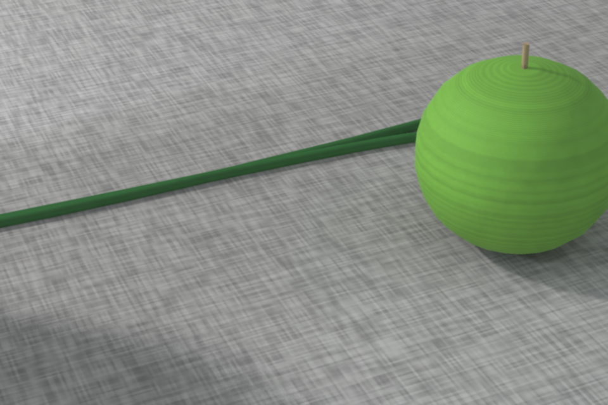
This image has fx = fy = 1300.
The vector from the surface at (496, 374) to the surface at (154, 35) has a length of 0.34 metres.
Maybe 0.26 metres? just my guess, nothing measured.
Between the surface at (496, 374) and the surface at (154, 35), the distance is 0.34 metres.
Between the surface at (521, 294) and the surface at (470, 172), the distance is 0.05 metres.
